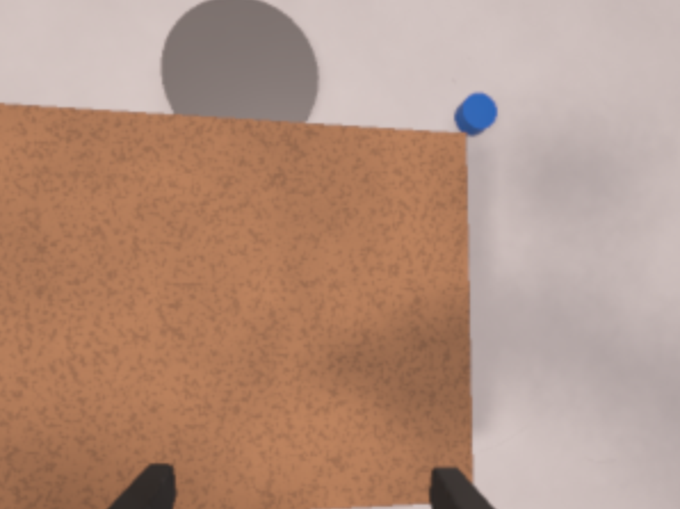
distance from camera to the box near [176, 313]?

20.9cm

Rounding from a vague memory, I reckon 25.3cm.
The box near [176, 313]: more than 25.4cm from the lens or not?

no

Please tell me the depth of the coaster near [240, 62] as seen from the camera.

32cm

